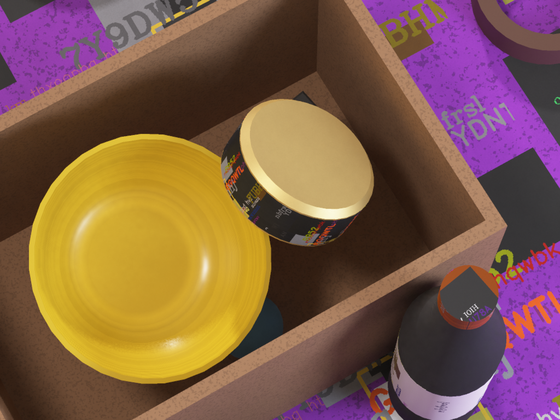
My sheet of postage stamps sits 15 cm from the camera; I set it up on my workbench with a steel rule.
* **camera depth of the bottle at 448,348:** 91.8 cm
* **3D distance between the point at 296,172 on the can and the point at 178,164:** 7.8 cm
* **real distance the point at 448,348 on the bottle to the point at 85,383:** 27.7 cm
